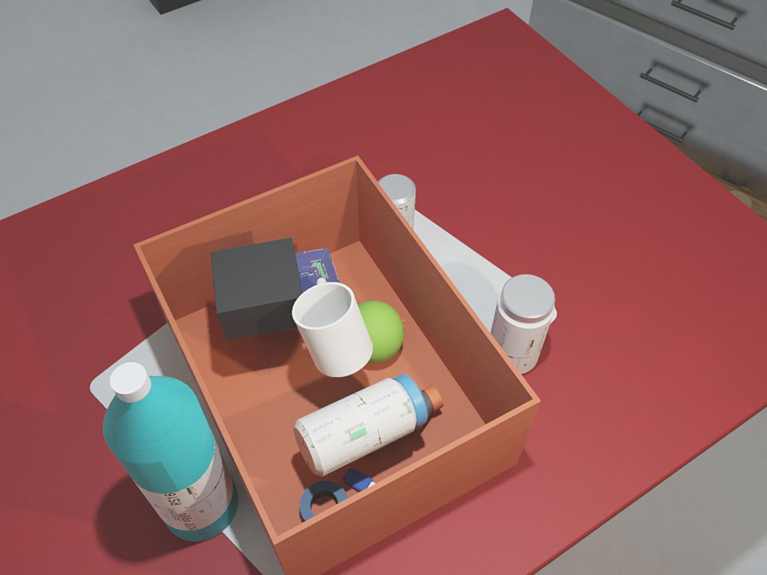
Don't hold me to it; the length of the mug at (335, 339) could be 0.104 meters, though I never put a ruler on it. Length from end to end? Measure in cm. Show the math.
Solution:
Depth ≈ 85.5 cm
Edges: (314, 286), (354, 372)
Span in the image = √((354 − 314)² + (372 − 286)²) = 95 px
Focal length ≈ 760 px
Actual span = depth × span in the image / focal length = 85.5 × 95 / 760 = 10.7 cm
